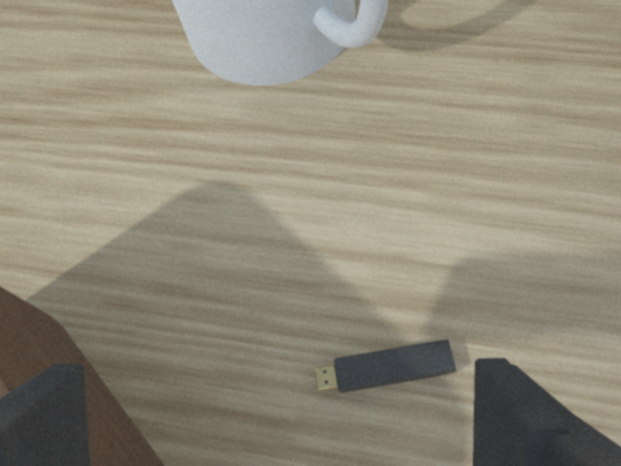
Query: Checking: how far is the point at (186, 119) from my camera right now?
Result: 254 mm
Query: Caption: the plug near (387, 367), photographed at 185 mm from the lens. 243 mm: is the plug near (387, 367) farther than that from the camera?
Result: Nope
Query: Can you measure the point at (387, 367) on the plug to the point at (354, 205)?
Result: 67 mm
